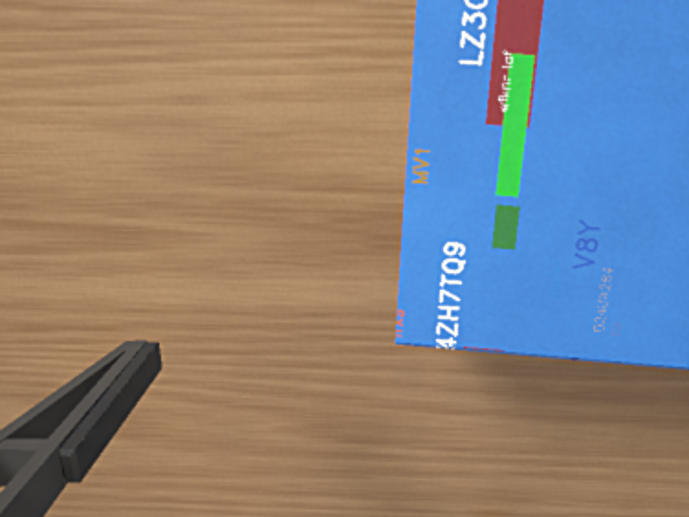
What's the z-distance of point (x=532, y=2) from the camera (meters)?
0.085 m

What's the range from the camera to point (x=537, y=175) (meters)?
0.094 m

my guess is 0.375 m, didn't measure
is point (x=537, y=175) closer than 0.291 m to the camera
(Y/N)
Y

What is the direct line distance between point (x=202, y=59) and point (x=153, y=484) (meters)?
0.094 m

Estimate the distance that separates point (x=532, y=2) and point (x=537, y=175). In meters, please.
0.024 m

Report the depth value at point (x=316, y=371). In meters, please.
0.144 m

